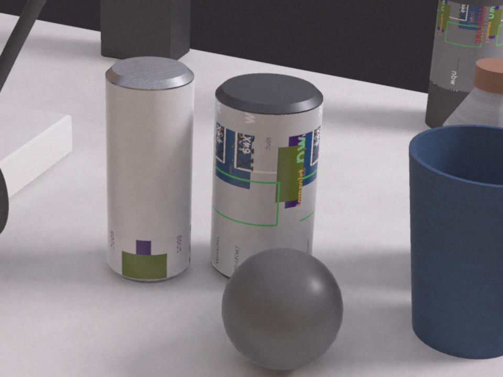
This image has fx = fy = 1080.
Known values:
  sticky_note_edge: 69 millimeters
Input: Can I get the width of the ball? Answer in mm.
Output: 65
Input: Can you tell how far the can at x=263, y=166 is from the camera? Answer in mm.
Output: 640
